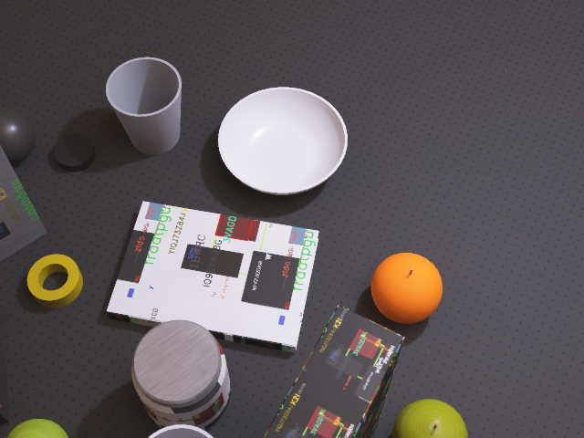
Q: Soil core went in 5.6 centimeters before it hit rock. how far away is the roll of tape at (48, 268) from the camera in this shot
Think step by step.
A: Real size ≈ 5.3 cm
Edge pixels: (32, 292), (78, 269)
Apparent size = sqrt((78 - 32)^2 + (292 - 269)^2) = 51 px
Focal length ≈ 820 px
Depth = focal length * real size / apparent size = 820 * 5.3 / 51 = 85.2 cm
